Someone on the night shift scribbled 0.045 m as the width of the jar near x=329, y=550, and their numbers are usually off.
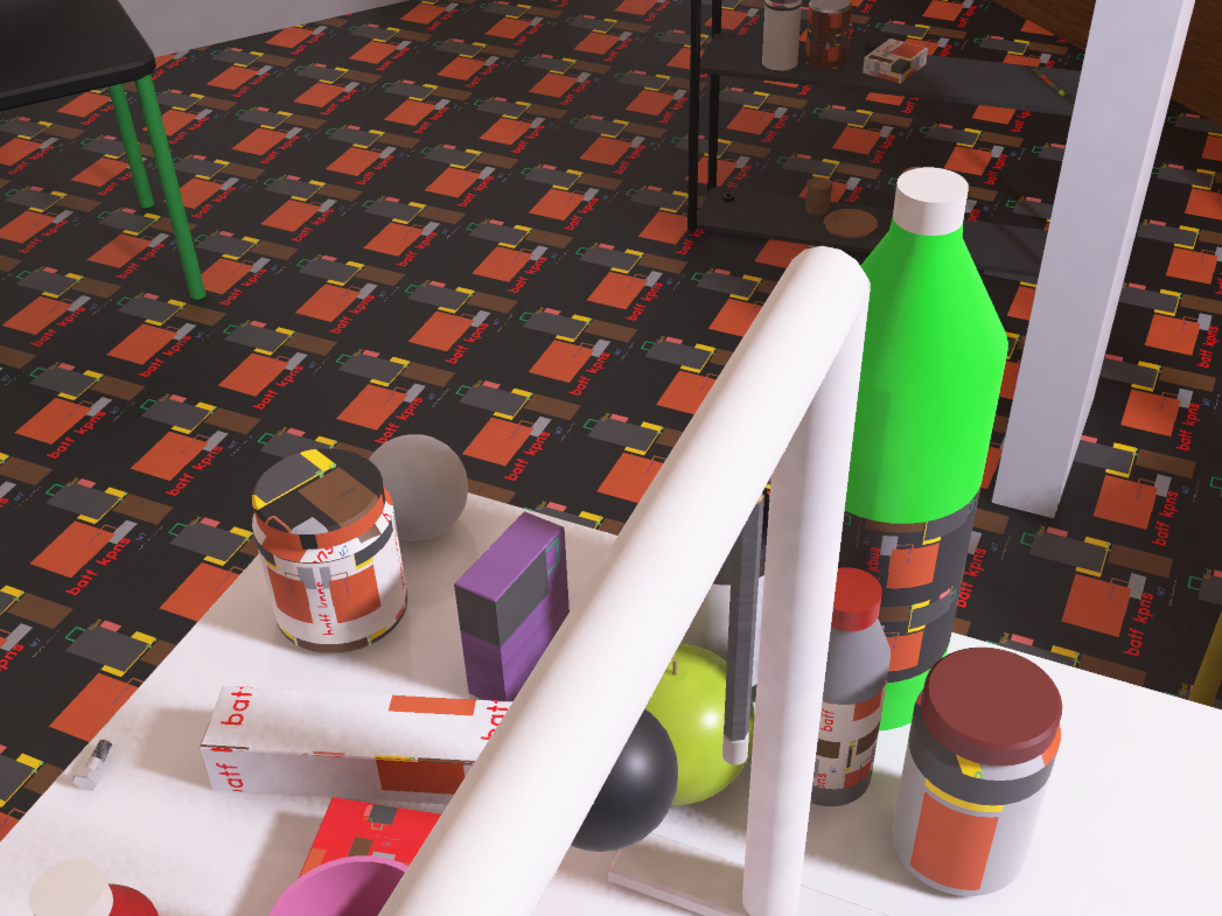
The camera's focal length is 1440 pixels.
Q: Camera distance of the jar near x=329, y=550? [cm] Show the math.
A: Physical size ≈ 7.6 cm
Edges: (263, 567), (397, 533)
Apparent size = √((397 − 263)² + (567 − 533)²) = 138 px
Depth = focal length × physical size / apparent size = 1440 × 7.6 / 138 = 79.3 cm
